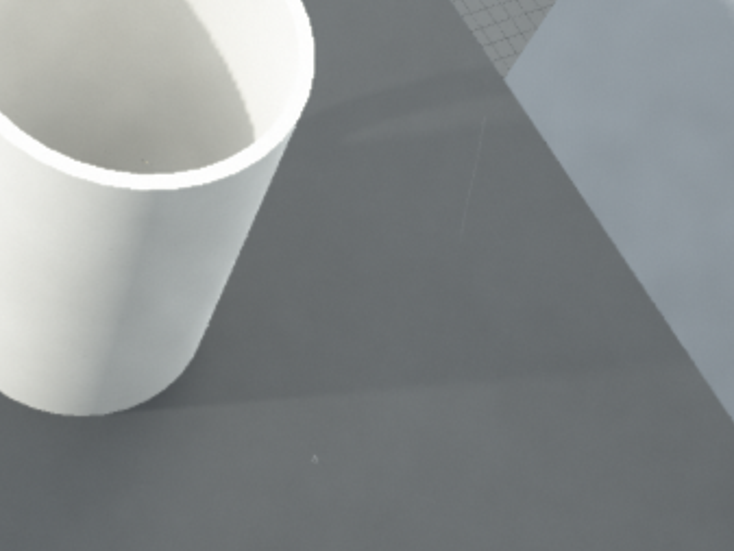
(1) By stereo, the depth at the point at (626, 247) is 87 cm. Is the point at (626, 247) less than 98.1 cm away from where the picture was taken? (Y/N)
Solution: Y
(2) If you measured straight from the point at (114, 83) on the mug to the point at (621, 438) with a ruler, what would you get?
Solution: 16.5 cm
